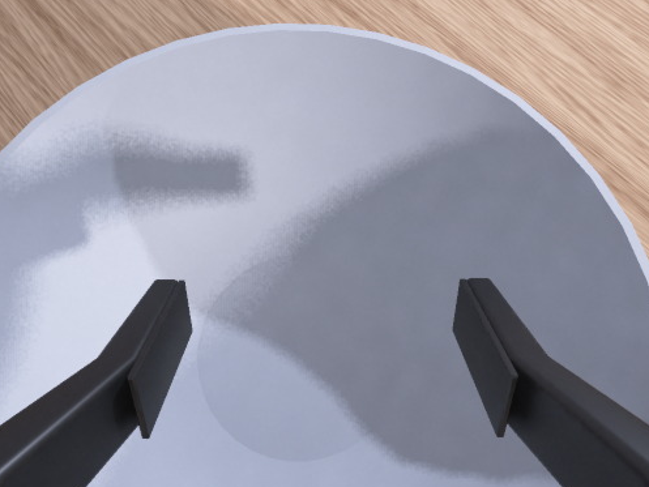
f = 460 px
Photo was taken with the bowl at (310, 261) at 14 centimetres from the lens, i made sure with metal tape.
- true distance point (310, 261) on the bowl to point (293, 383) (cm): 3.6
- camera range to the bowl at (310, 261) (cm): 14
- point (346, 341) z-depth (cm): 13.1
